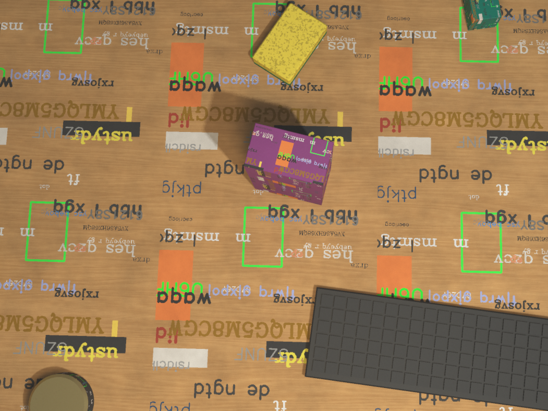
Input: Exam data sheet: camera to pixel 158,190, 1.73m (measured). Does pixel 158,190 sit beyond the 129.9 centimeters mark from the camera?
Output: Yes
